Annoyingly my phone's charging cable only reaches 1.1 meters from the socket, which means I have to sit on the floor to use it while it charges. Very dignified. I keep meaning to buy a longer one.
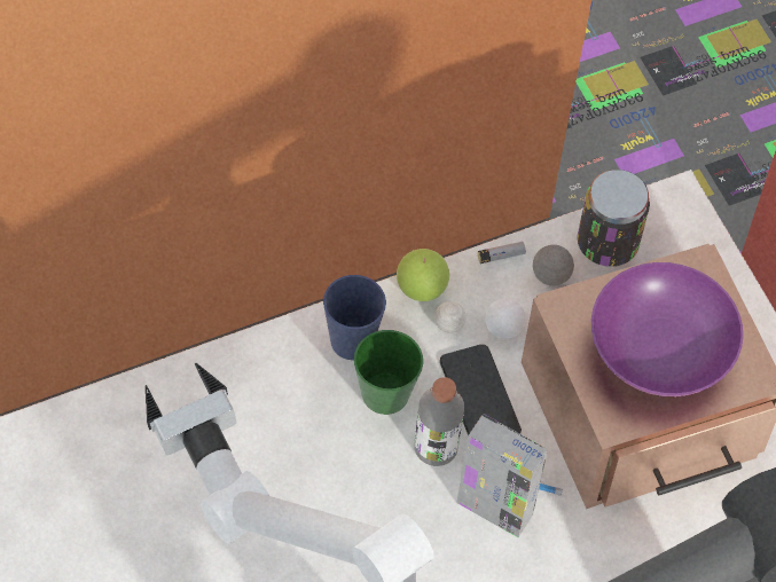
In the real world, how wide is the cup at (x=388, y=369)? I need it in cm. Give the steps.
Distance from the camera ≈ 317.9 cm
Endpoints: (357, 372), (421, 372)
Apparent span = 421 - 357 = 64 px
Focal length ≈ 2410 px
Real span = distance from the camera · apparent span / focal length = 317.9 · 64 / 2410 = 8.4 cm
